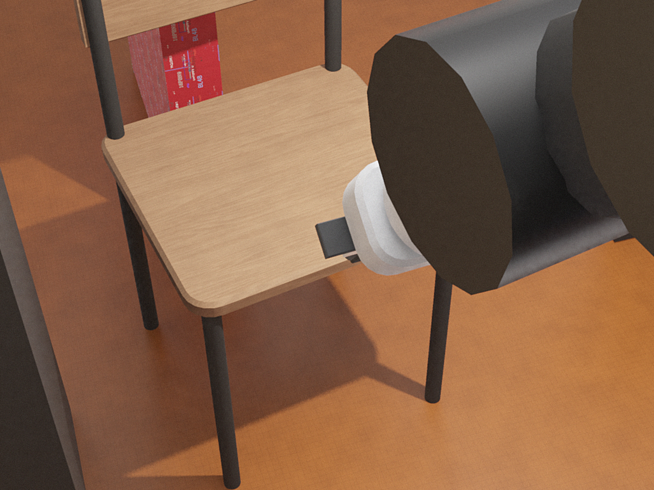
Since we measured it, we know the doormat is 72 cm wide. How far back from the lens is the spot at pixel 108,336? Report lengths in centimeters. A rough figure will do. Roughly 205 cm from the viewpoint.
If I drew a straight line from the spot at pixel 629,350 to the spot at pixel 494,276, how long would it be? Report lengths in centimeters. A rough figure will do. Looks like 172 cm.
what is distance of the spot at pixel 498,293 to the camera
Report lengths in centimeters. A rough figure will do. Roughly 212 cm from the viewpoint.
